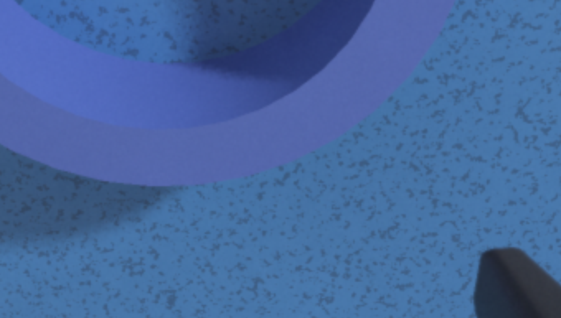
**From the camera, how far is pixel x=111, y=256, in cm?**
22.2

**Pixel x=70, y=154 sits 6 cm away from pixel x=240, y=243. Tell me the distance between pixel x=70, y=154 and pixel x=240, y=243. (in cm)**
6

